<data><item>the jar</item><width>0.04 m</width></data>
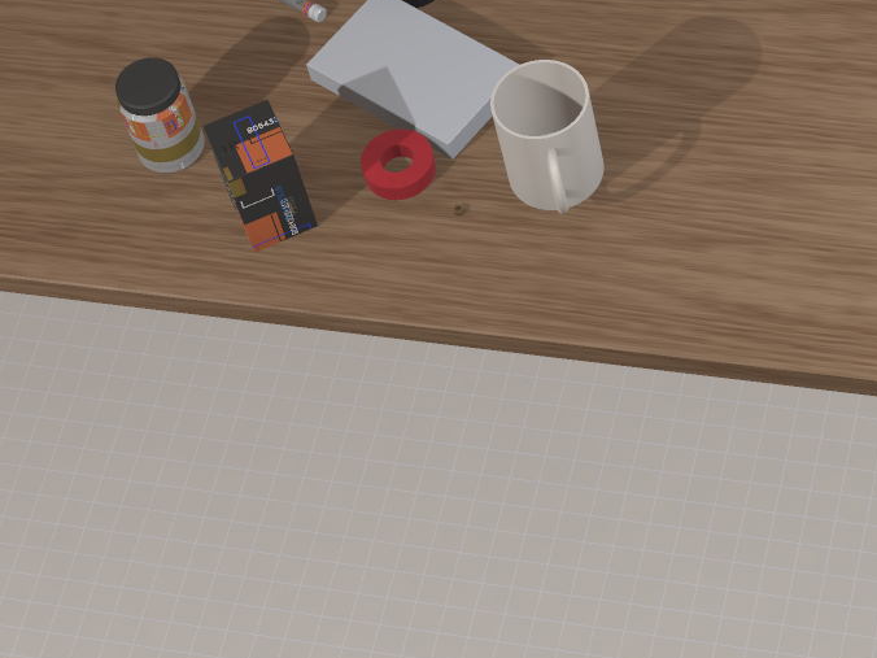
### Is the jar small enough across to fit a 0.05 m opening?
Yes

